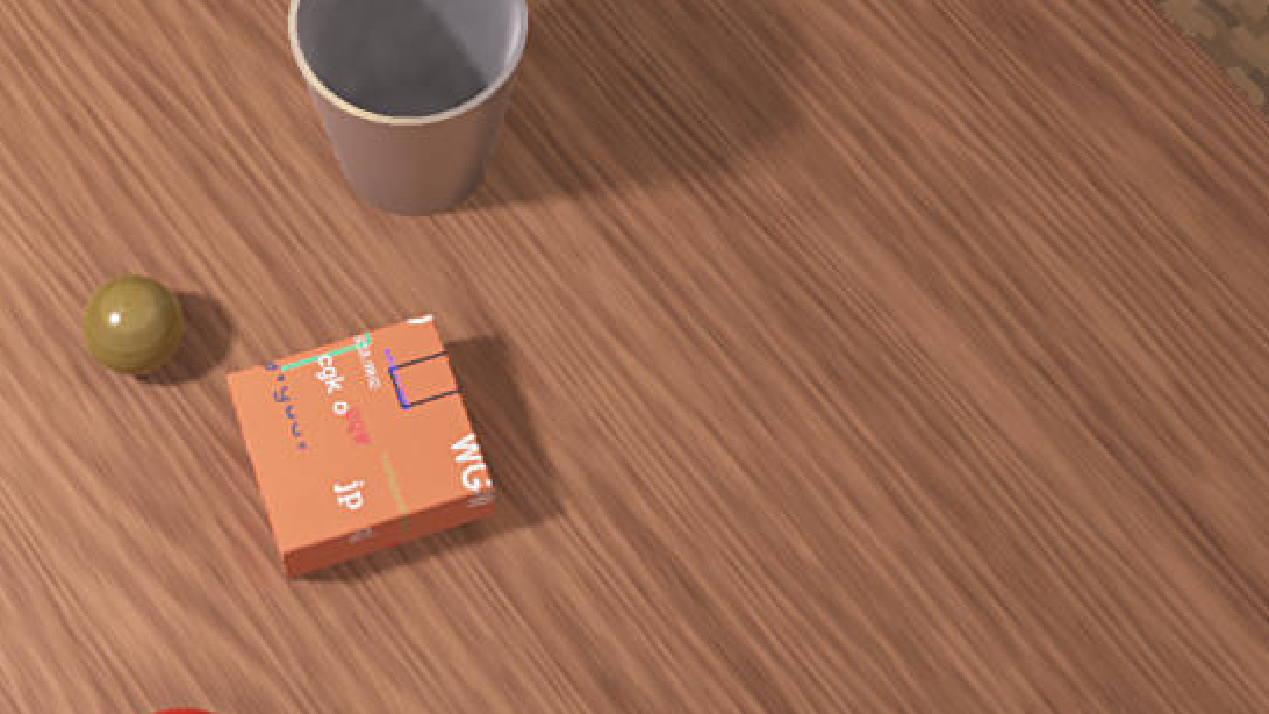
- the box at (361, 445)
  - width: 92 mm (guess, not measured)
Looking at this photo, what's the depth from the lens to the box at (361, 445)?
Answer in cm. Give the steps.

Actual span ≈ 8.4 cm
Edges: (255, 477), (466, 412)
Span in pixels = √((466 - 255)² + (477 - 412)²) = 221 px
Focal length ≈ 2460 px
Depth = focal length · actual span / span in pixels = 2460 · 8.4 / 221 = 93.5 cm
